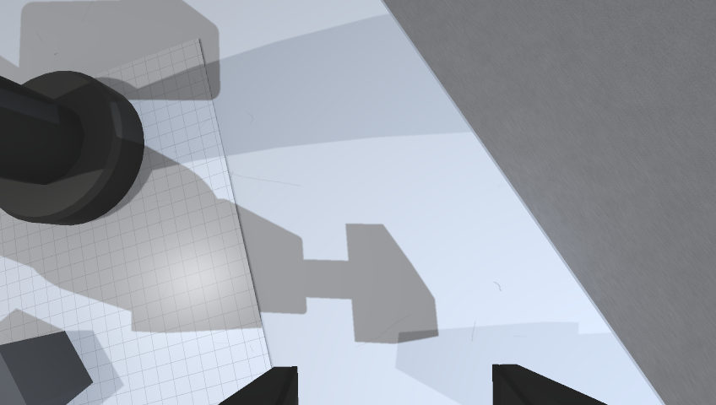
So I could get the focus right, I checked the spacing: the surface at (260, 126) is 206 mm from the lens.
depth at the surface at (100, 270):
204 mm
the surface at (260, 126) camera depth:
206 mm
